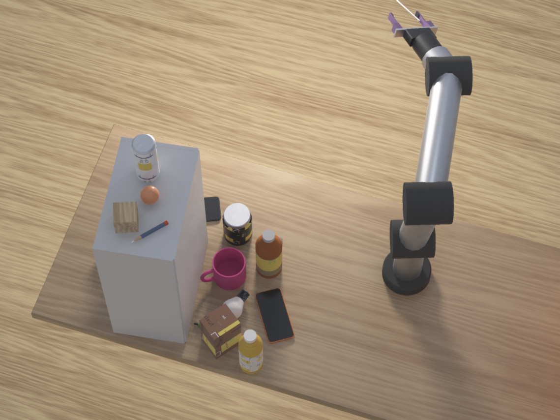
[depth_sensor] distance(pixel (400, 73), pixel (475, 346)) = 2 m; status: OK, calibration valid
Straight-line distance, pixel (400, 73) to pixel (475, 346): 2 m.
